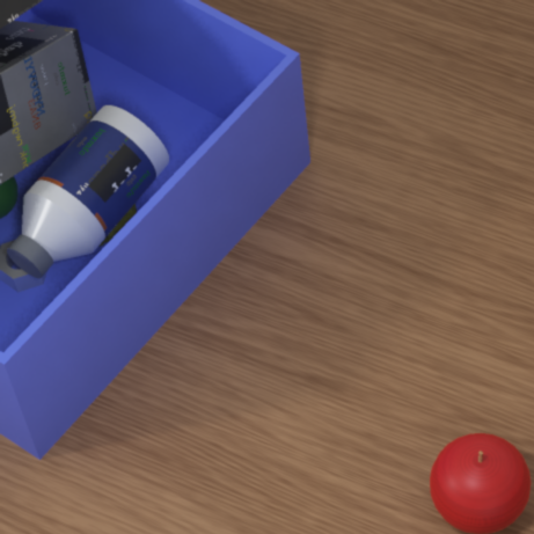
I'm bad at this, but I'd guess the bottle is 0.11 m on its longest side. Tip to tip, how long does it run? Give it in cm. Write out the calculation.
Distance from the camera ≈ 129.8 cm
Endpoints: (21, 267), (144, 124)
Span in the image = √((144 − 21)² + (267 − 124)²) = 189 px
Focal length ≈ 1890 px
Actual span = distance from the camera × span in the image ÷ focal length = 129.8 × 189 ÷ 1890 = 13.0 cm
